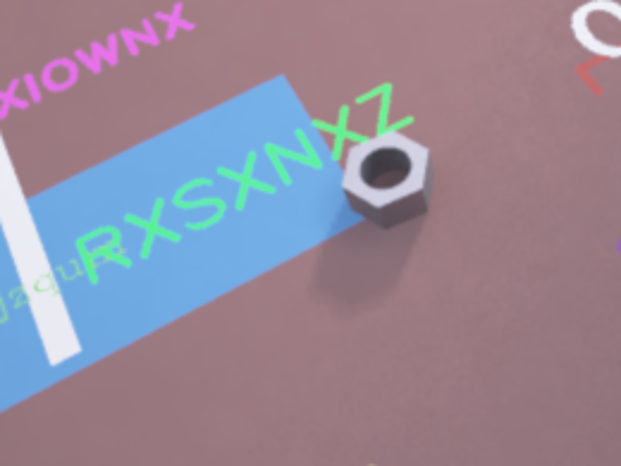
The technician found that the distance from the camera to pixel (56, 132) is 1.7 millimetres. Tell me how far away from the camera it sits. About 412 millimetres, going by the photo. Is 1.7 millimetres a typo?
